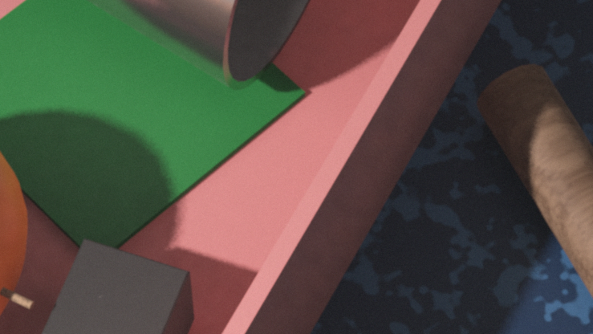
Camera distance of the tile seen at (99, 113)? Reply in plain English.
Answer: Approximately 744 mm.
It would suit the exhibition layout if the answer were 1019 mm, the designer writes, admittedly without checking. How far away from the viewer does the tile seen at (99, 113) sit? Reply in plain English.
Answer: Somewhere near 744 mm.
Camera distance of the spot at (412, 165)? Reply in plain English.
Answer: 741 mm from the camera.
